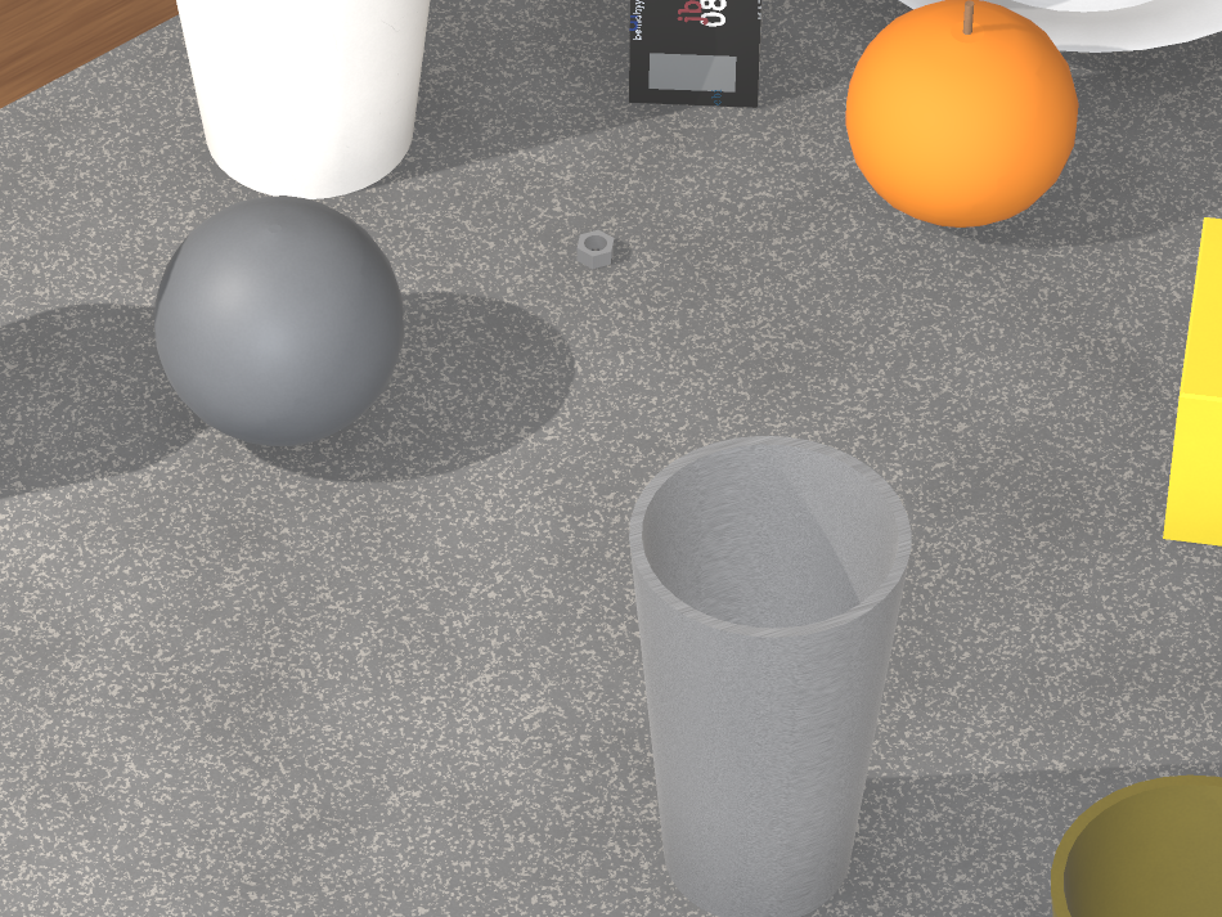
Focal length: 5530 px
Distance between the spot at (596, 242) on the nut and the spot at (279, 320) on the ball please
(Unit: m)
0.13 metres
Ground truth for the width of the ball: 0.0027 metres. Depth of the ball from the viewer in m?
1.44 metres
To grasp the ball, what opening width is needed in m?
0.0027 metres can't be right. It looks like about 0.07 metres.
